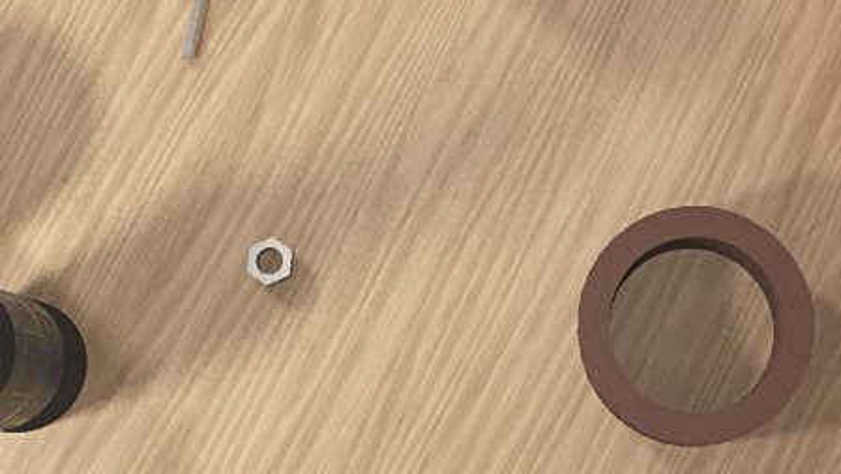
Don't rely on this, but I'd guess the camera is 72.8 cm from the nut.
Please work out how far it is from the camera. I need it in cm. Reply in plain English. 91.3 centimeters from the camera.
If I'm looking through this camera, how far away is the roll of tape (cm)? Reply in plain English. Around 87.4 centimeters.
